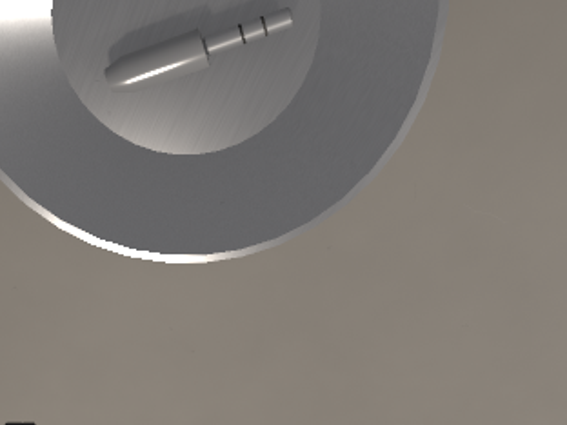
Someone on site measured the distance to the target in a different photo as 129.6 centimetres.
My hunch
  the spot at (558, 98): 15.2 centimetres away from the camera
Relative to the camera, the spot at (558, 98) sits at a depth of 25.1 centimetres.
